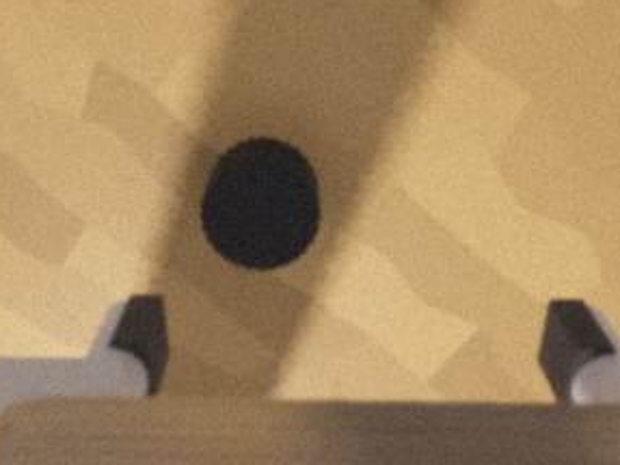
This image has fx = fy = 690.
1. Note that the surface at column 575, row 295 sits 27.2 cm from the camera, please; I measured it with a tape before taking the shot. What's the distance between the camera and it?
27.2 cm
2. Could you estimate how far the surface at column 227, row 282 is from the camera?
26.7 cm
